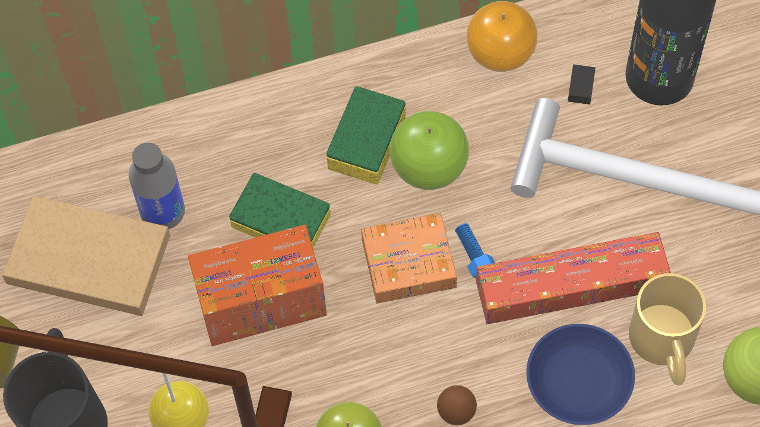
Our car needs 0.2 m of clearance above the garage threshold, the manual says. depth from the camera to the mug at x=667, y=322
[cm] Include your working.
Physical size ≈ 9.6 cm
Edges: (653, 363), (680, 275)
Apparent size = √((680 - 653)² + (363 - 275)²) = 92 px
Focal length ≈ 1820 px
Depth = focal length × physical size / apparent size = 1820 × 9.6 / 92 = 189.9 cm
